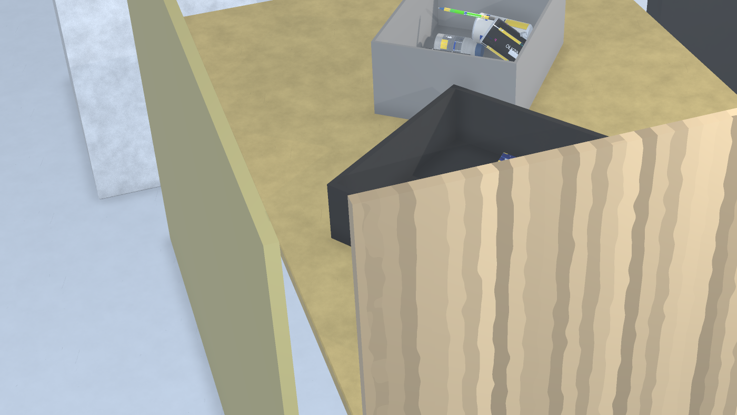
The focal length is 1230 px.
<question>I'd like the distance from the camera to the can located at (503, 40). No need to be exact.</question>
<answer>260 centimeters</answer>
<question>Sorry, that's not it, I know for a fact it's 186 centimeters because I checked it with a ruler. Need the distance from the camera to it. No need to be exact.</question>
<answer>186 centimeters</answer>
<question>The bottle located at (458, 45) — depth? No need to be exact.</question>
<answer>192 centimeters</answer>
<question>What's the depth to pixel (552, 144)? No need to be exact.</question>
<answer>165 centimeters</answer>
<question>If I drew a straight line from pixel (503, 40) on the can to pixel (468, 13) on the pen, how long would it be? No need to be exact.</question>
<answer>8 centimeters</answer>
